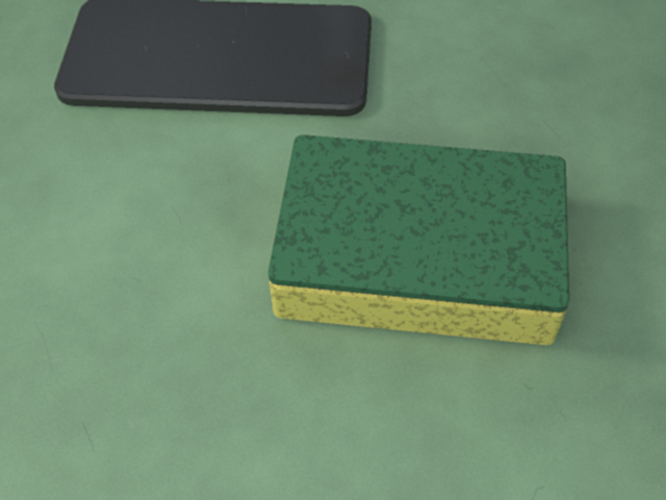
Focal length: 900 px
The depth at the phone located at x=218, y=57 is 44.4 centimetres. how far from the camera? 44.4 centimetres
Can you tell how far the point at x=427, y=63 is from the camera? approx. 45.1 centimetres
